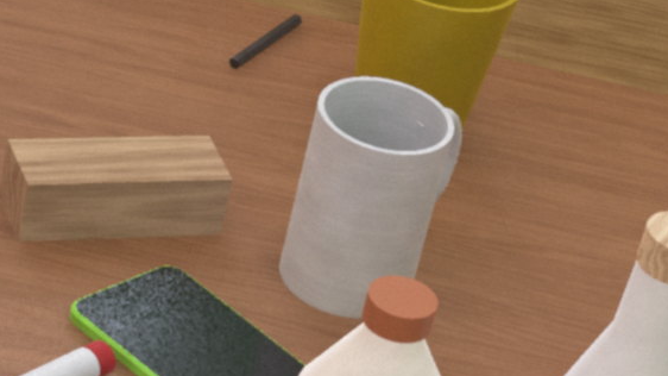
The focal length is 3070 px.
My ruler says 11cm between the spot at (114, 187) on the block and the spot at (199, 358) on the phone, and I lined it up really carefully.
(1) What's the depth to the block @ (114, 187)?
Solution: Depth: 149cm.
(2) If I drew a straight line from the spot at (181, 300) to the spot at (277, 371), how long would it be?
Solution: It comes to 6cm.
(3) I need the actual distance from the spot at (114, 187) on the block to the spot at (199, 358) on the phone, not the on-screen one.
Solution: Straight line: 11cm.
